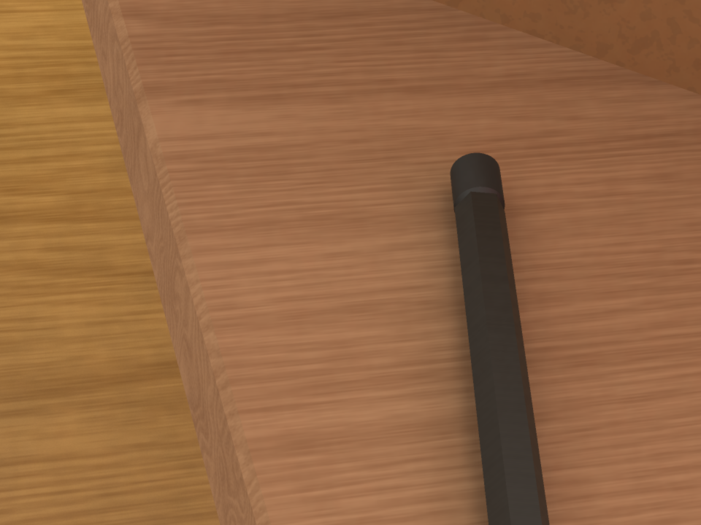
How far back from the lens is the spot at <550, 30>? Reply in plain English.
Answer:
Relative to the camera, the spot at <550, 30> sits at a depth of 0.418m.
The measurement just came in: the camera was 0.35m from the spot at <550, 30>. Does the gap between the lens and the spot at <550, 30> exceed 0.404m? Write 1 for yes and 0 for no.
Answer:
0
